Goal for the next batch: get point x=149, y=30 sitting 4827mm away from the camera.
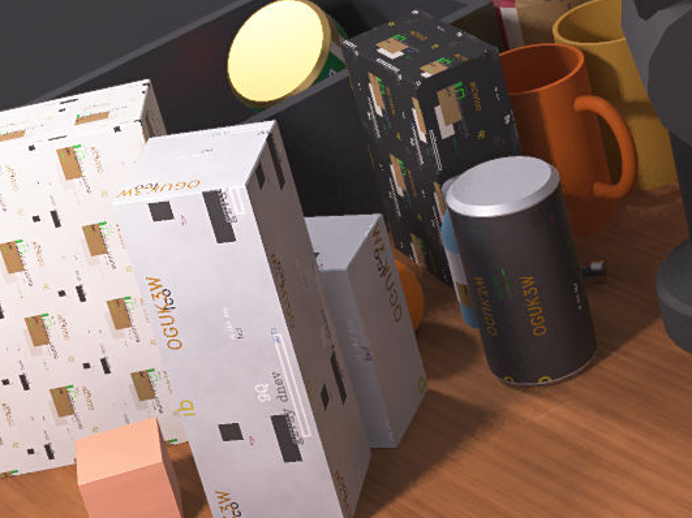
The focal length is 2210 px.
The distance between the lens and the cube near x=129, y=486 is 1238mm.
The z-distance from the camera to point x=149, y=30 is 4103mm.
